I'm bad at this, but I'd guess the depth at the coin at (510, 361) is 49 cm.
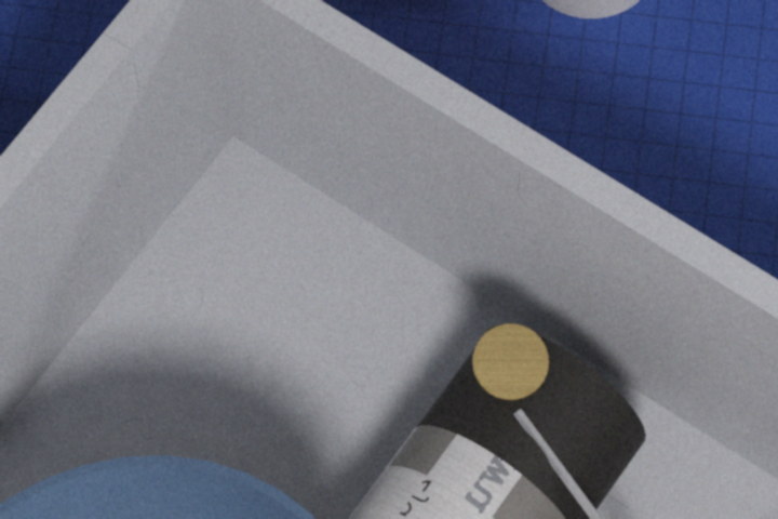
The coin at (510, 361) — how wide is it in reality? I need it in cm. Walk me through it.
Distance from the camera: about 87.6 cm
Endpoints: (472, 361), (548, 361)
Span in pixels = 548 - 472 = 76 px
Focal length: about 2920 px
True span = distance from the camera * span in pixels / focal length = 87.6 * 76 / 2920 = 2.3 cm
